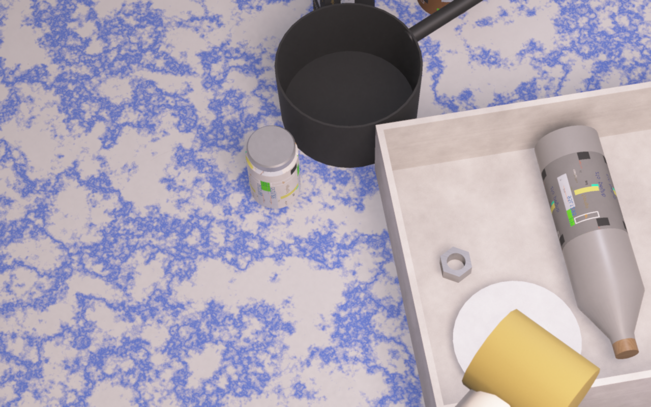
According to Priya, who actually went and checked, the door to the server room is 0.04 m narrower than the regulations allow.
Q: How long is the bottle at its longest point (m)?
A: 0.32
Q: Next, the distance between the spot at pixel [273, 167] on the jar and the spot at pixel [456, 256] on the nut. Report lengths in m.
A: 0.27
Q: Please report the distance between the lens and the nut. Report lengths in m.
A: 1.84
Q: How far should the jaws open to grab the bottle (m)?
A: 0.09
